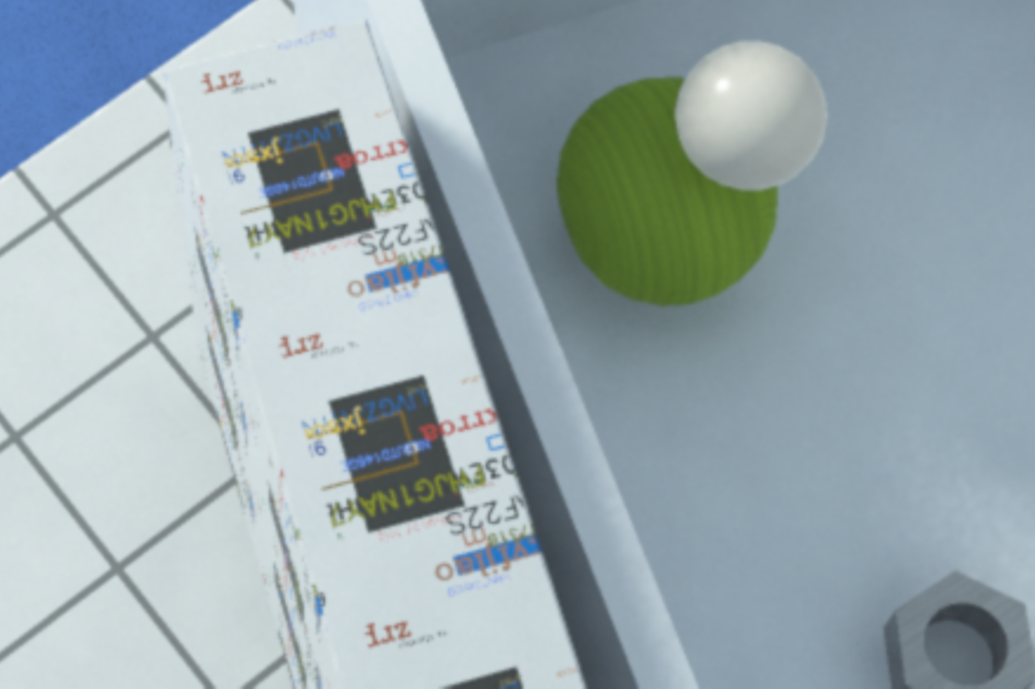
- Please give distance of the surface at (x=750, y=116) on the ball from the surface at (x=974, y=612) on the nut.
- The distance from the surface at (x=750, y=116) on the ball to the surface at (x=974, y=612) on the nut is 16.7 centimeters.
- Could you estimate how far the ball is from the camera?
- The distance from the camera to the ball is 77.8 centimeters.
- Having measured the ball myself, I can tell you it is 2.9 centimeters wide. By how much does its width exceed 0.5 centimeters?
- It works out to 2.4 centimeters.
